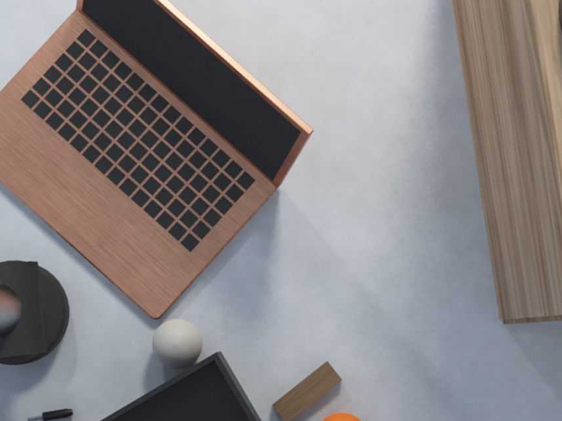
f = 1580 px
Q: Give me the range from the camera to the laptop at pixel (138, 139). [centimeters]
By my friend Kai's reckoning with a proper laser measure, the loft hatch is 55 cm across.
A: 181 cm
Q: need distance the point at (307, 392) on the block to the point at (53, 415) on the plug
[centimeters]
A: 29 cm
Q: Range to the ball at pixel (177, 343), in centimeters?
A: 175 cm
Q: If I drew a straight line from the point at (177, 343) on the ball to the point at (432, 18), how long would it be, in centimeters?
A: 48 cm
